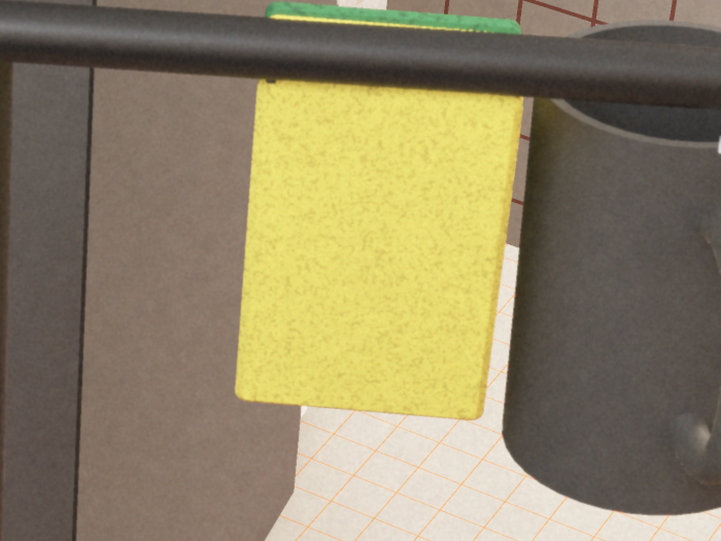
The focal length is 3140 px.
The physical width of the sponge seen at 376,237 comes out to 2.5 inches.
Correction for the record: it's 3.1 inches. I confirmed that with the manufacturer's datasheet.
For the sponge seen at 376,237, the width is 3.1 inches.
